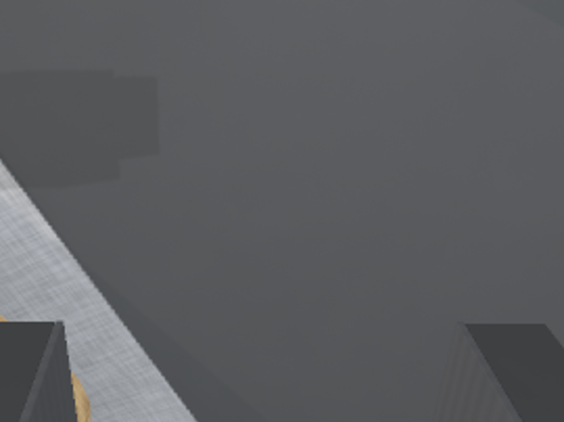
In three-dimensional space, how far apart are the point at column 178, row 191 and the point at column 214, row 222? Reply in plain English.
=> A straight line from the point at column 178, row 191 to the point at column 214, row 222 would be 1.8 cm long.
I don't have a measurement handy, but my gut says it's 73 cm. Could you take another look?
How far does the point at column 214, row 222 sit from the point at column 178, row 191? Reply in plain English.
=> In the real scene, the point at column 178, row 191 and the point at column 214, row 222 are separated by 1.8 cm, point to point.
